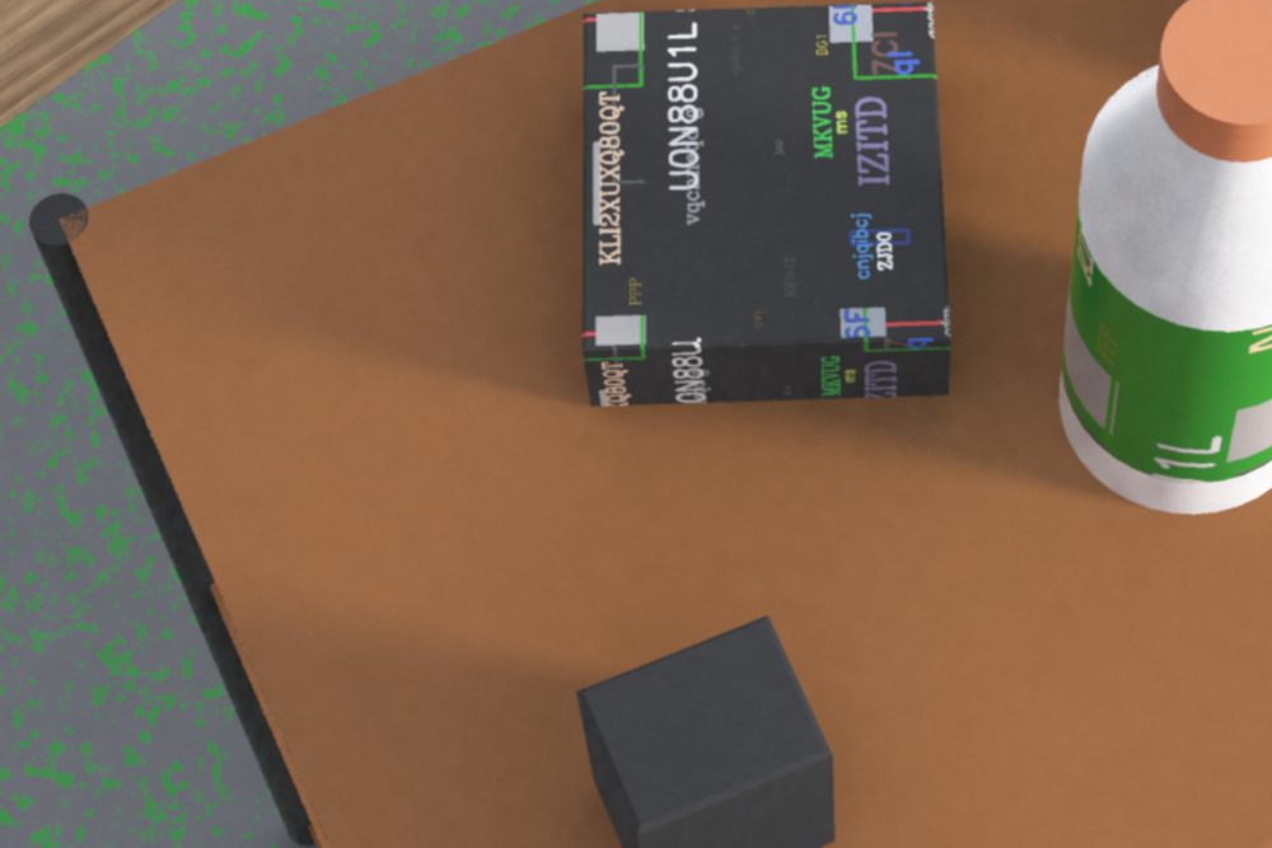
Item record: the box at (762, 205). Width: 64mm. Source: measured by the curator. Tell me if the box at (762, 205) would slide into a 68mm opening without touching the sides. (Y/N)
Y

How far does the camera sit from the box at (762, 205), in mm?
It's 616mm away.

